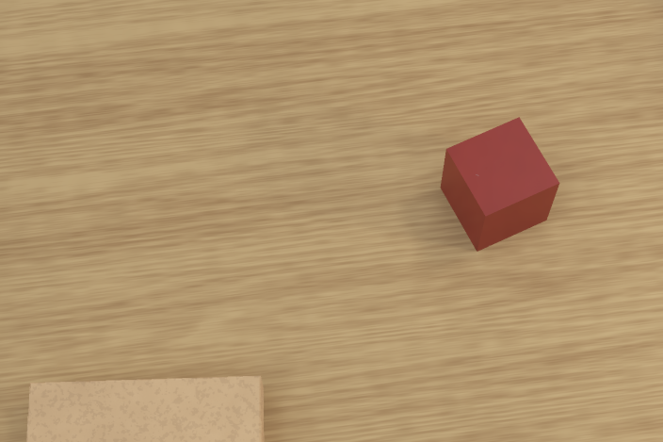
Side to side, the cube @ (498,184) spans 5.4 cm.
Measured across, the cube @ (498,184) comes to 5.4 cm.
